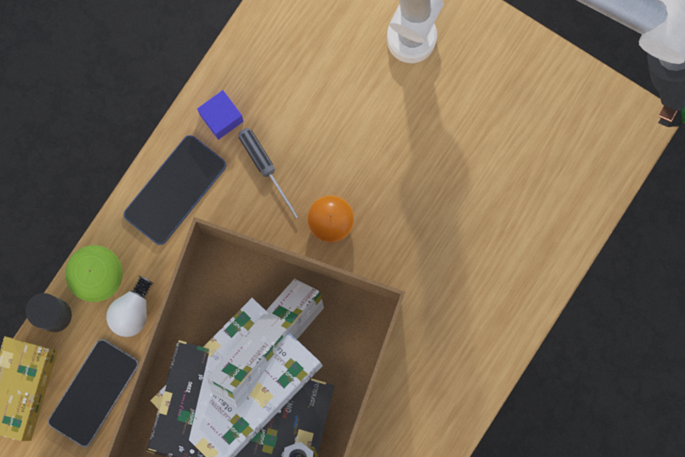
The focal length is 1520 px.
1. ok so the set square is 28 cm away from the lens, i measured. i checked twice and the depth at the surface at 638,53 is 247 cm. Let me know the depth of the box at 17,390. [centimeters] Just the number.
178
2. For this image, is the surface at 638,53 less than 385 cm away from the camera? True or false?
true
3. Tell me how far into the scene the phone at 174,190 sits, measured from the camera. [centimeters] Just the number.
187
